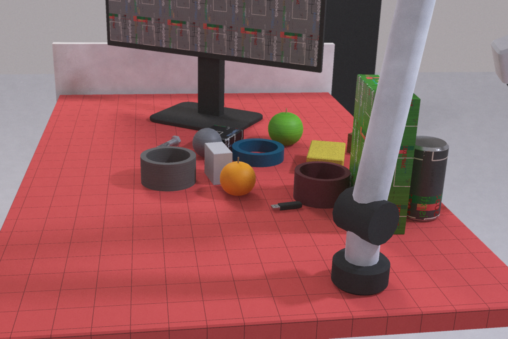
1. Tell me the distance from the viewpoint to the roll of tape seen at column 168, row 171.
113.1 cm
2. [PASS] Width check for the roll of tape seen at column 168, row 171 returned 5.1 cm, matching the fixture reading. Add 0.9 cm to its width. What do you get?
6 cm
